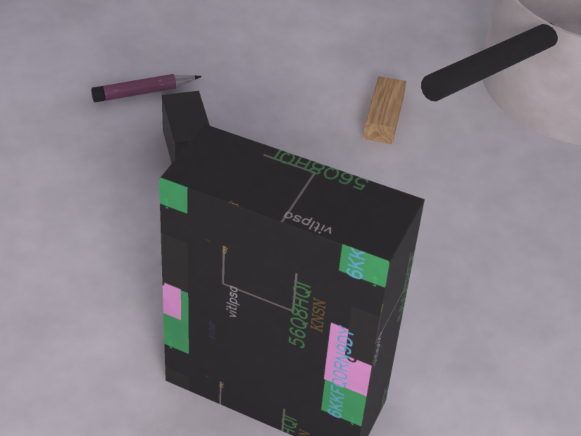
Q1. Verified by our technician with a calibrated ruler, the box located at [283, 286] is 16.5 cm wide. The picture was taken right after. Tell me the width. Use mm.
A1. 165 millimeters

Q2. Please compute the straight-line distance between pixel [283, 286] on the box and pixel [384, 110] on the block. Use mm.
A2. about 377 millimeters

